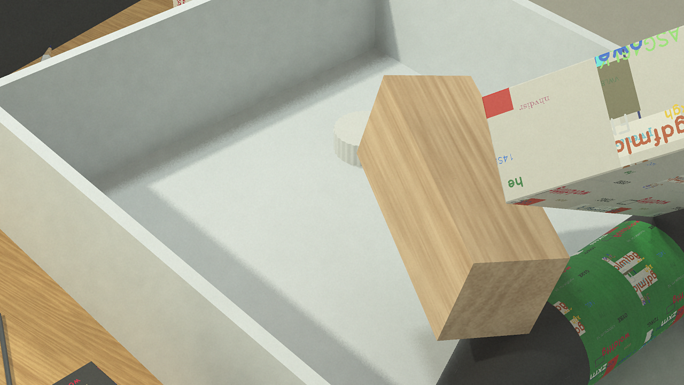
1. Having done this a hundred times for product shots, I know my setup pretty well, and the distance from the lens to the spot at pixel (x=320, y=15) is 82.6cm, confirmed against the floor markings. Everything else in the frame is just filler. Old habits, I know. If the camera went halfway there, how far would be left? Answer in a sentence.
It works out to 41.3cm.
